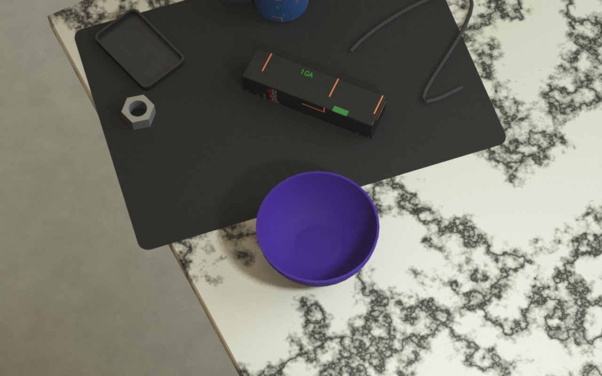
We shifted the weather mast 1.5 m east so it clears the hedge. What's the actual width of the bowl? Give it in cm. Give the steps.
Distance from the camera ≈ 192.9 cm
Edge pixels: (275, 186), (359, 269)
Size in pixels = √((359 - 275)² + (269 - 186)²) = 118 px
Focal length ≈ 1540 px
True size = distance from the camera · size in pixels / focal length = 192.9 · 118 / 1540 = 14.8 cm
